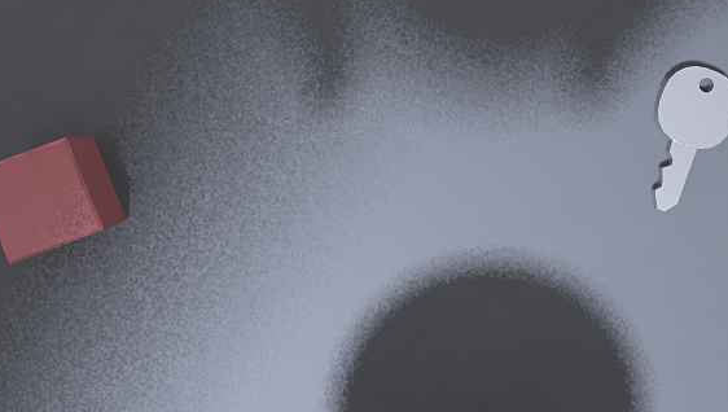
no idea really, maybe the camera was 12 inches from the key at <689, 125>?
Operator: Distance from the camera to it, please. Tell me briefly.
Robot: Estimated at 9.3 inches.
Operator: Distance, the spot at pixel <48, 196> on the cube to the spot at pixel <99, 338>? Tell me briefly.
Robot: Around 1.8 inches.
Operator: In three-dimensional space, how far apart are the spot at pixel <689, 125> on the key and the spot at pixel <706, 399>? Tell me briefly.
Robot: Looks like 3.1 inches.
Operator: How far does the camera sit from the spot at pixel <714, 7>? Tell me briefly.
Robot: 9.3 inches or so.
